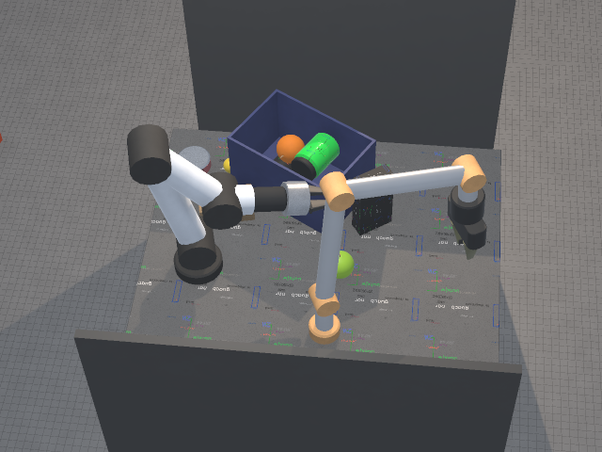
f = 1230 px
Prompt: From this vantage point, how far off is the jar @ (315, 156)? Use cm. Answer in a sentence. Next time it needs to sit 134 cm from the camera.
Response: It's roughly 295 cm from the lens.

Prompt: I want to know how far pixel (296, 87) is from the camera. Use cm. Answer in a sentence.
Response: I'd say 349 cm.

